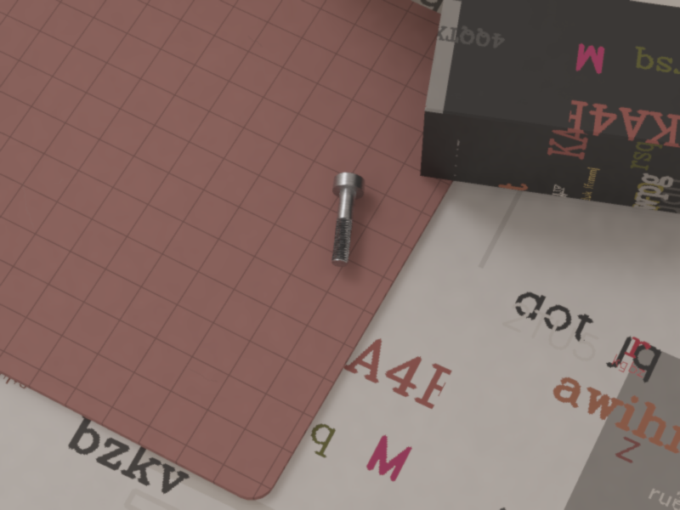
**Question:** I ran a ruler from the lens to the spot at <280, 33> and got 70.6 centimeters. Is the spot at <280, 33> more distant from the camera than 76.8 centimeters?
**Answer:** no

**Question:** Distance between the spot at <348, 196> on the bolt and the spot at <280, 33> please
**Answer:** 7.1 centimeters

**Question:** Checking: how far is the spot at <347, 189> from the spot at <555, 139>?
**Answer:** 7.1 centimeters

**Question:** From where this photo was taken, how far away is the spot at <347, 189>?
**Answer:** 67 centimeters

